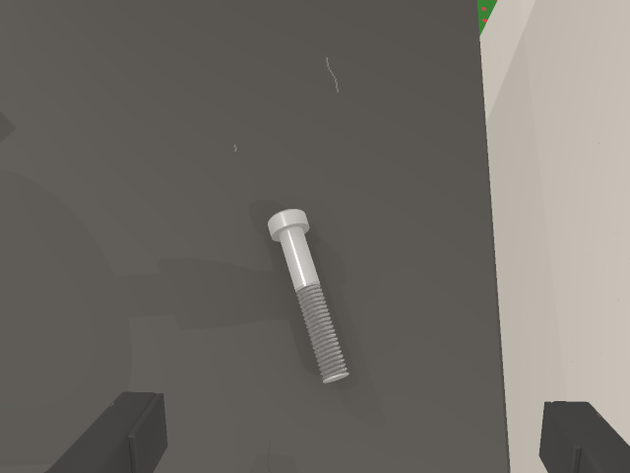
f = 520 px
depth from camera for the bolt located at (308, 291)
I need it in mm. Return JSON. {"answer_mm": 192}
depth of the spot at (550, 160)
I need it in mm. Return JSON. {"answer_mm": 804}
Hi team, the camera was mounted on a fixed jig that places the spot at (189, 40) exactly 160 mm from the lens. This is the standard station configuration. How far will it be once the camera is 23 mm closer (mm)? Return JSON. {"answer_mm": 137}
